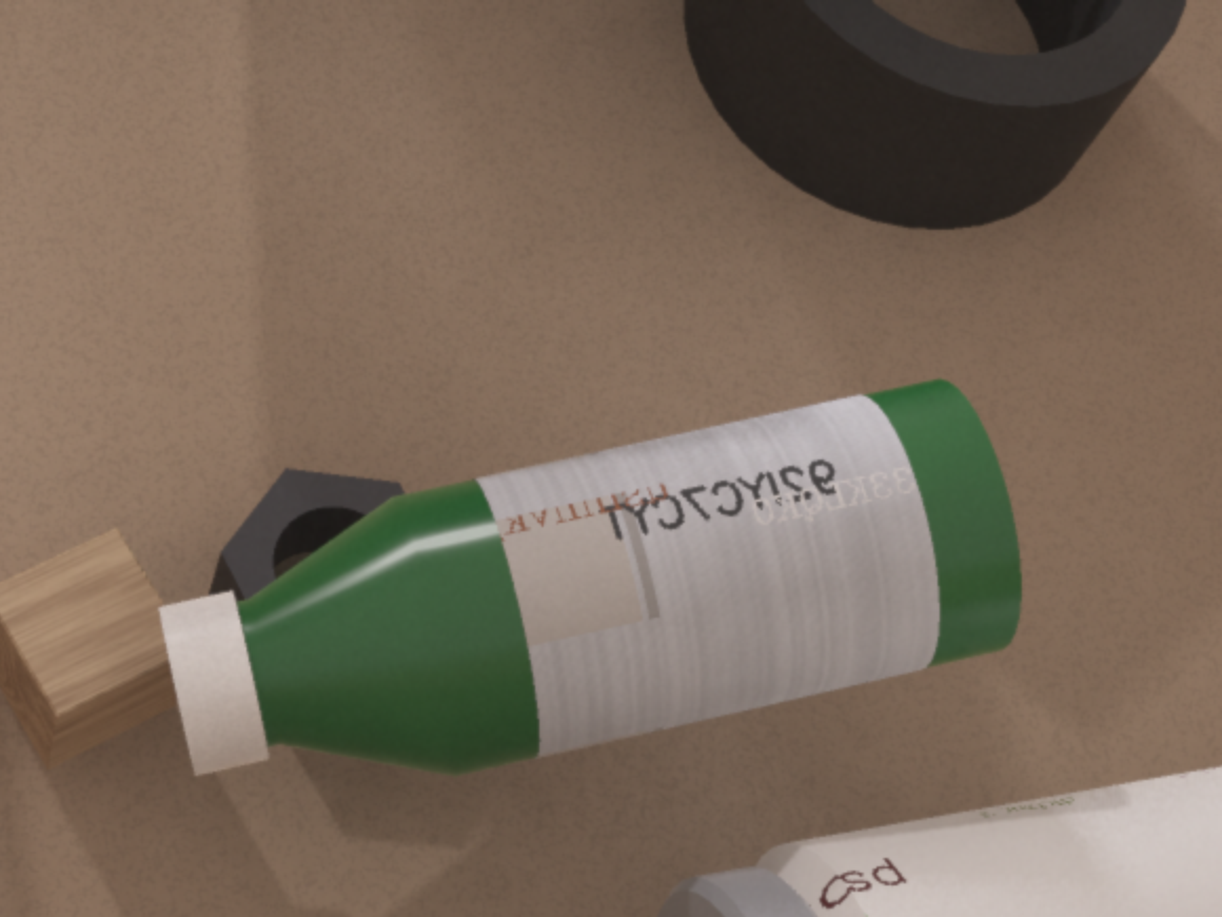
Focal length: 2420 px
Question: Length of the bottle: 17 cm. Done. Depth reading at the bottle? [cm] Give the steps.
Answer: Physical size: about 17.0 cm (your figure)
Endpoints: (178, 691), (1010, 504)
Size in the image = sqrt((1010 - 178)^2 + (691 - 504)^2) = 853 px
Distance from the camera = focal length * physical size / size in the image = 2420 * 17.0 / 853 = 48.2 cm
